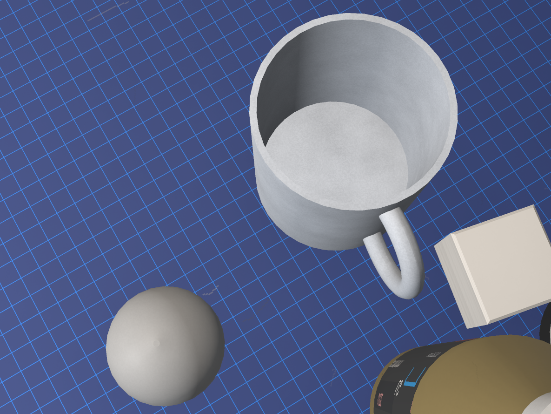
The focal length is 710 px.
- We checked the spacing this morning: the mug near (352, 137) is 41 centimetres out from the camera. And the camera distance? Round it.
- In camera coordinates, the mug near (352, 137) has a depth of 41 centimetres.
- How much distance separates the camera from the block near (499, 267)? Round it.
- The distance from the camera to the block near (499, 267) is 36 centimetres.
